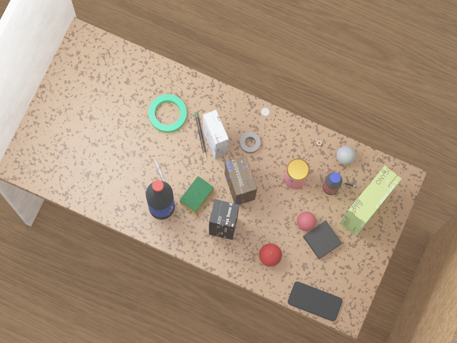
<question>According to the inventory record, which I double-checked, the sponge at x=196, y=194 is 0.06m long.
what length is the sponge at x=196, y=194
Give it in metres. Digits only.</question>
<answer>0.06</answer>
